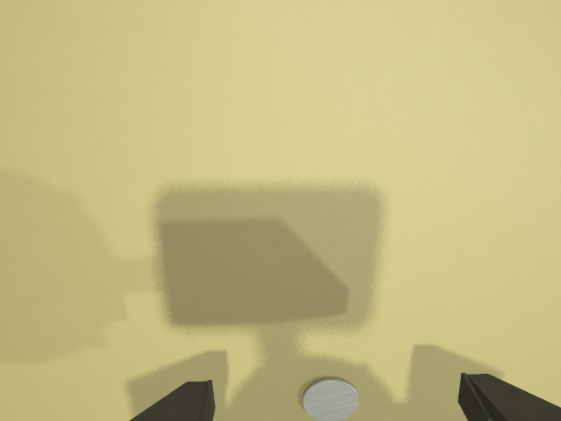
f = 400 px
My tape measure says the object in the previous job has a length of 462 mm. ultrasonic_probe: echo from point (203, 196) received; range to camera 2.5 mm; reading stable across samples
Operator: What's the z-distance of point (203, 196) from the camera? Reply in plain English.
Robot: About 116 mm, going by the photo. Is 2.5 mm a typo?
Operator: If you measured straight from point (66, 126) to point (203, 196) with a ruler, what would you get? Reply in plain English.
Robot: Somewhere around 41 mm.
